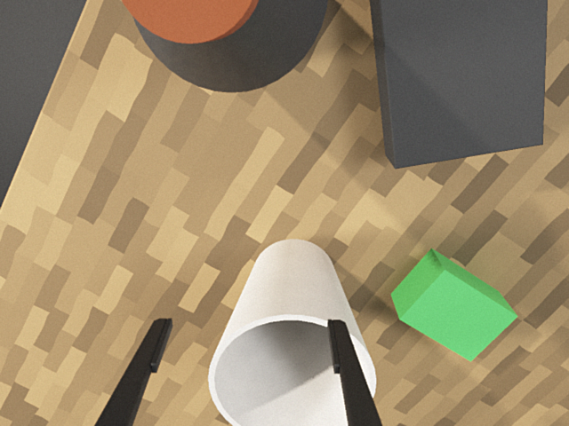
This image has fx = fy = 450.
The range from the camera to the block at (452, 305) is 30.3 centimetres.
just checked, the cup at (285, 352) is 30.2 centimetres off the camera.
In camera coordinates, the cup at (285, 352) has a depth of 30.2 centimetres.
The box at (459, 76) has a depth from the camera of 24.5 centimetres.
